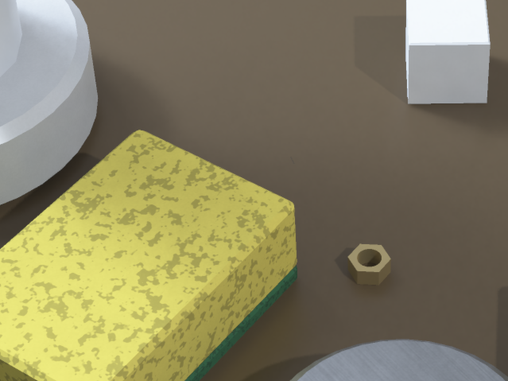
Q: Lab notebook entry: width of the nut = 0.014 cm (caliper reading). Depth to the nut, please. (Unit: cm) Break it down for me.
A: 0.014 cm can't be right, so I'll go by the picture.
Physical size ≈ 1.4 cm
Edge pixels: (348, 264), (390, 264)
Size in pixels = 390 − 348 = 42 px
Focal length ≈ 1770 px
Depth = focal length × physical size / size in pixels = 1770 × 1.4 / 42 = 59.0 cm
